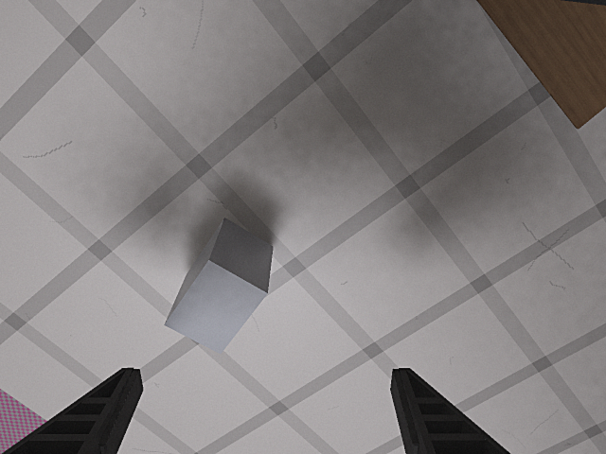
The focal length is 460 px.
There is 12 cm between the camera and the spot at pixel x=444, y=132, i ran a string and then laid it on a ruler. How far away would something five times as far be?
60 cm
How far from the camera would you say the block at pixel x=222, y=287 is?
Approx. 11.1 cm
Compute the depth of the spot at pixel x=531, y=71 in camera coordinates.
Approx. 11.4 cm
